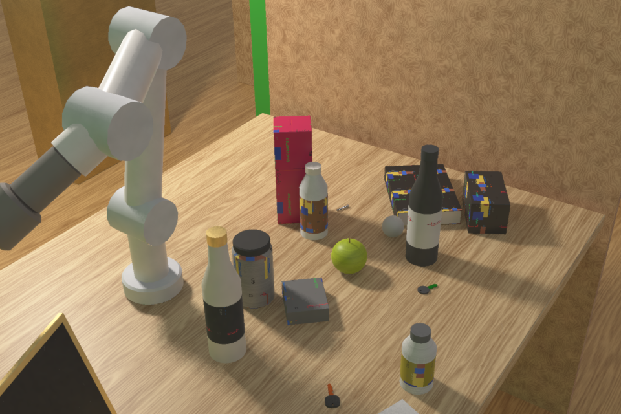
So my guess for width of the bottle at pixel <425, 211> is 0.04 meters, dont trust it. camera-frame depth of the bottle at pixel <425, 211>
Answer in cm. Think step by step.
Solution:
True size ~ 5.8 cm
Edges: (409, 203), (442, 206)
Size in the image = sqrt((442 - 409)**2 + (206 - 203)**2) = 33 px
Focal length ~ 760 px
Distance from the camera = focal length * true size / size in the image = 760 * 5.8 / 33 = 133.6 cm
